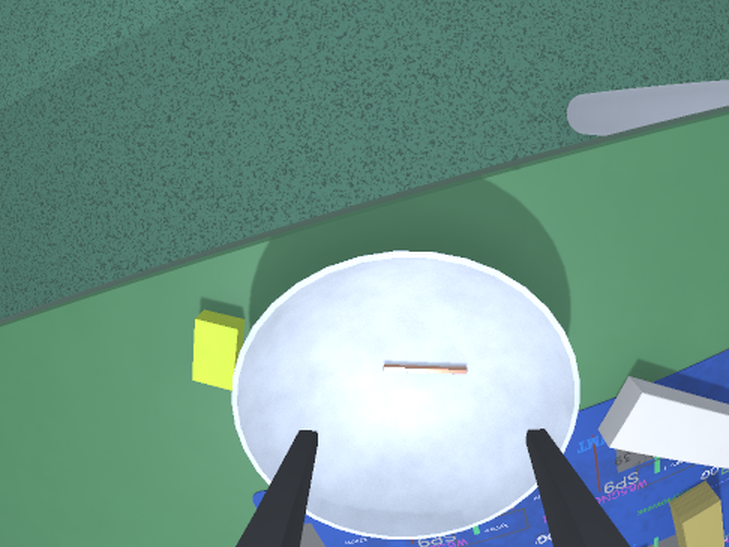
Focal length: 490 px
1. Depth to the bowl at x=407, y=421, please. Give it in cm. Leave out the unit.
30.1
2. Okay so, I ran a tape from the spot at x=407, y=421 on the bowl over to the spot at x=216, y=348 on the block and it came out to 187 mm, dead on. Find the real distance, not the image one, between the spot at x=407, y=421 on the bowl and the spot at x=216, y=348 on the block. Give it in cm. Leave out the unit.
18.7
